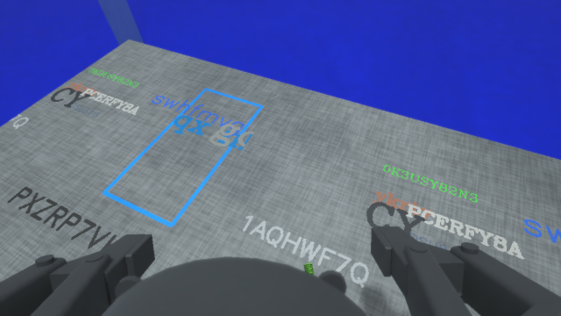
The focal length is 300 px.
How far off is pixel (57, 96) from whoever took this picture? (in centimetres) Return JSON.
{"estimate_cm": 26.8}

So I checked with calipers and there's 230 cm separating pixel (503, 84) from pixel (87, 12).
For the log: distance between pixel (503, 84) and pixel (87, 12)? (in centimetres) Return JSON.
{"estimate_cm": 230}

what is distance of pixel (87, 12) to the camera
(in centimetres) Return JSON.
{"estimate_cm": 182.2}

